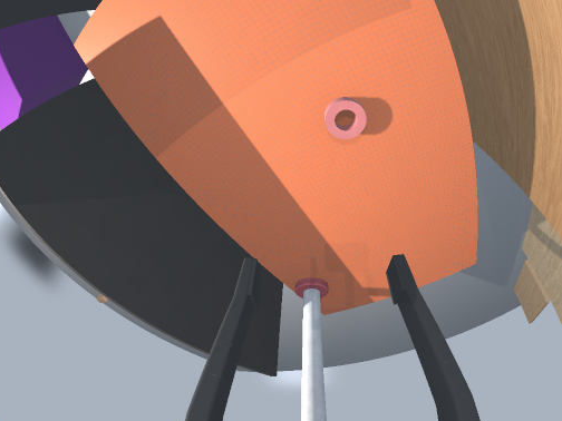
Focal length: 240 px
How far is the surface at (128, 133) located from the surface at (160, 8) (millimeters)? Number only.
418

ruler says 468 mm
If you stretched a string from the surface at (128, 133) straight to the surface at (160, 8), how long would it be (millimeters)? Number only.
468

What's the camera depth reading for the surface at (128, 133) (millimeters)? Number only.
628

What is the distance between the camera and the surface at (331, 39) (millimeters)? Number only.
283

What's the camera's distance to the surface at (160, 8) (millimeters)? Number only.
258

